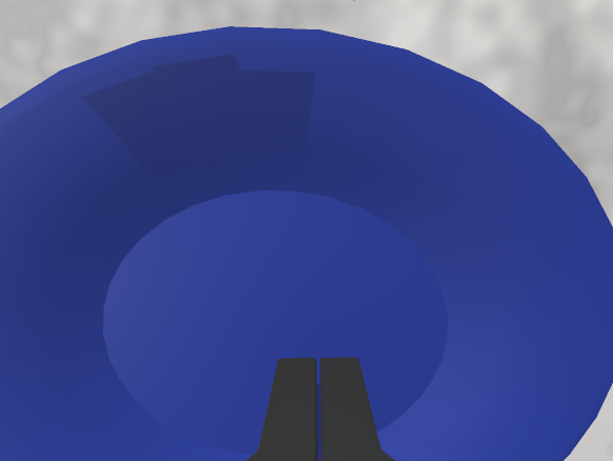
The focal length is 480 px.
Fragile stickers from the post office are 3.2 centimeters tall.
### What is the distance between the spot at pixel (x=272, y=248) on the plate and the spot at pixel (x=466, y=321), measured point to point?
5.6 centimeters

